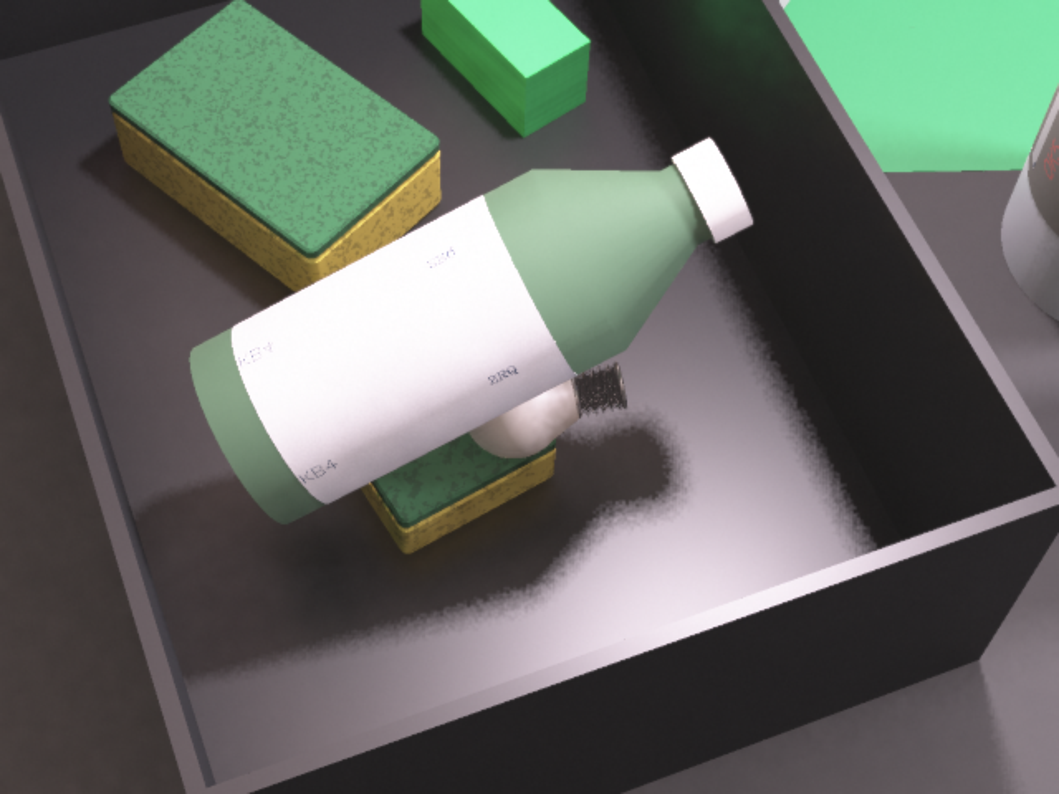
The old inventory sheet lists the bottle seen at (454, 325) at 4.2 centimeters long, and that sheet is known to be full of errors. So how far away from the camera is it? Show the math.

Real size ≈ 17.5 cm
Edges: (220, 446), (734, 179)
Size in the image = √((734 - 220)² + (446 - 179)²) = 579 px
Focal length ≈ 1780 px
Depth = focal length × real size / size in the image = 1780 × 17.5 / 579 = 53.8 cm
